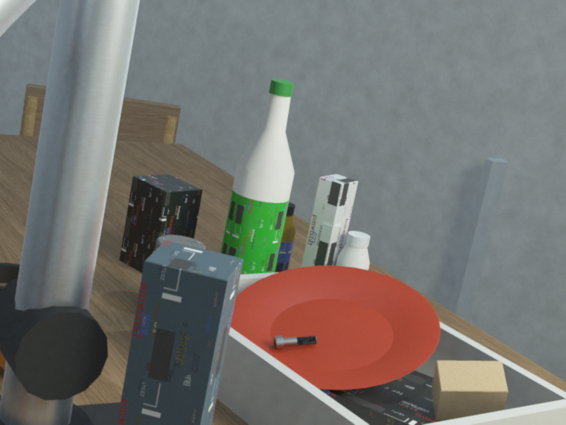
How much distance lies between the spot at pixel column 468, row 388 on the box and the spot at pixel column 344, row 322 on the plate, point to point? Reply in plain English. Straight-line distance, the spot at pixel column 468, row 388 on the box to the spot at pixel column 344, row 322 on the plate: 20.4 centimeters.
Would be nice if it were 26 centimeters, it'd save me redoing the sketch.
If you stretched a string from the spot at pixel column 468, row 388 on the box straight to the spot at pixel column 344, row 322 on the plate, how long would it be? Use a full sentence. The vector from the spot at pixel column 468, row 388 on the box to the spot at pixel column 344, row 322 on the plate has a length of 20.4 centimeters.
